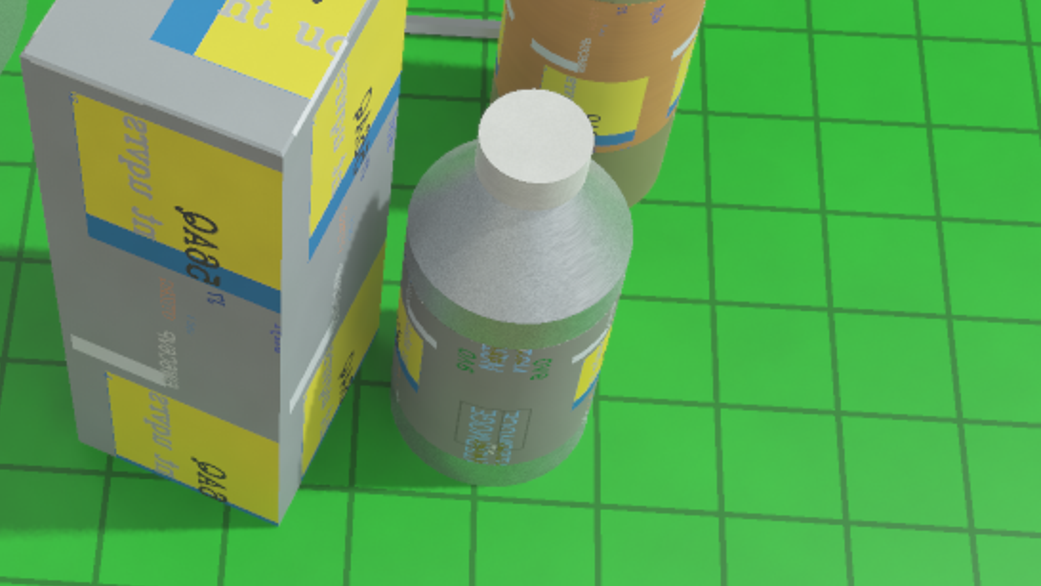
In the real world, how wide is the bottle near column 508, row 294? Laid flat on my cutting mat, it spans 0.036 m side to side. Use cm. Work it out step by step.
Actual span ≈ 3.6 cm (your figure)
No estimate is needed, so the answer is 3.6 cm.
